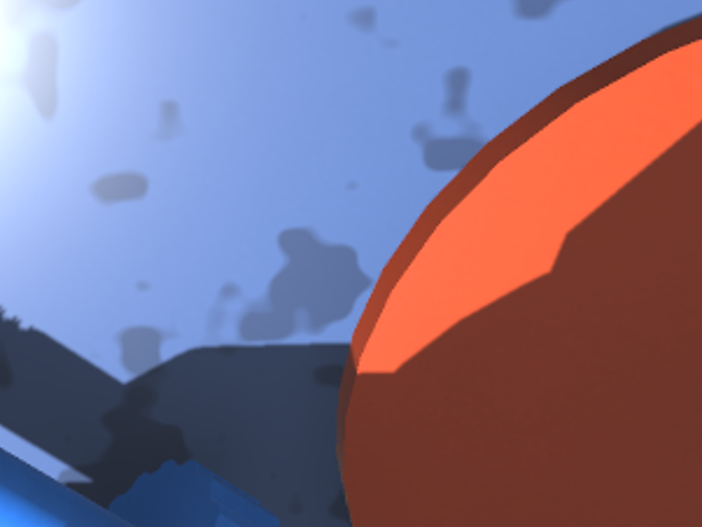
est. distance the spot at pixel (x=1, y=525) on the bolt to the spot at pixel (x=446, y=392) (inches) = 2
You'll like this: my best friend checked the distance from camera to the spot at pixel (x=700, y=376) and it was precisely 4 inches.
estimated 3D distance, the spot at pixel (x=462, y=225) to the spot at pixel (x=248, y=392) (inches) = 1
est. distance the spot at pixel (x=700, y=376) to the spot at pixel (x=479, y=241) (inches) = 1
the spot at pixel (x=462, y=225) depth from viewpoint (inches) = 3
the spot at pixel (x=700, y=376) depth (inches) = 4
